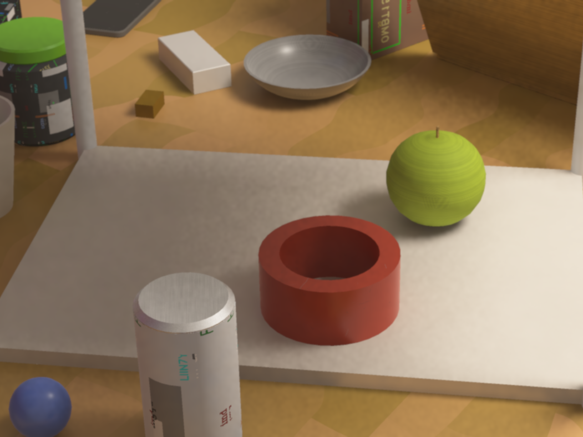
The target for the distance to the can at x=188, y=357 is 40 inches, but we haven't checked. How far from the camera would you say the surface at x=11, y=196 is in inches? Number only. 48
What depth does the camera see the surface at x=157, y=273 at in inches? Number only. 43.6
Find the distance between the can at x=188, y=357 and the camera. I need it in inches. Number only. 34.2
